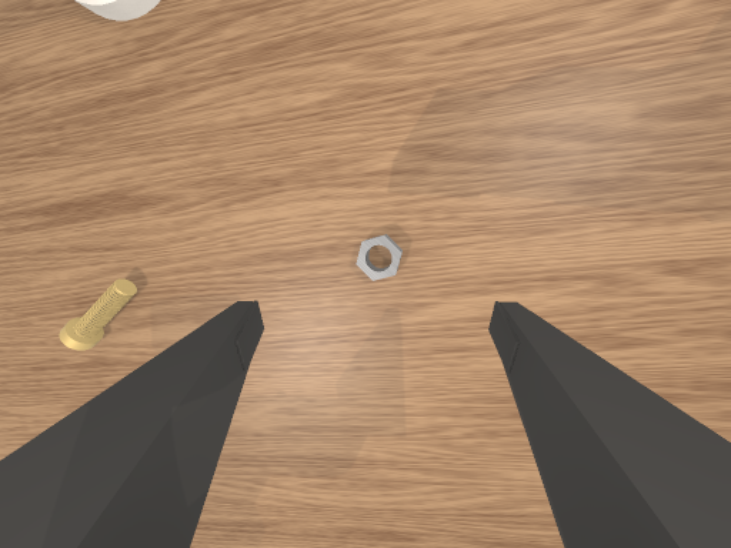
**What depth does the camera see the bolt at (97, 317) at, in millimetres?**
242

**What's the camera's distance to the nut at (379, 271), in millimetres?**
206

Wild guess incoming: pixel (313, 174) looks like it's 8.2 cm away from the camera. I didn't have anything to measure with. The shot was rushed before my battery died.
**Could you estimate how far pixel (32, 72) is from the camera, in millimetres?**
236

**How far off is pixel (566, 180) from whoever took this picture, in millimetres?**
191

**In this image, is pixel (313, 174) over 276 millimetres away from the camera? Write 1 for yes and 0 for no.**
0

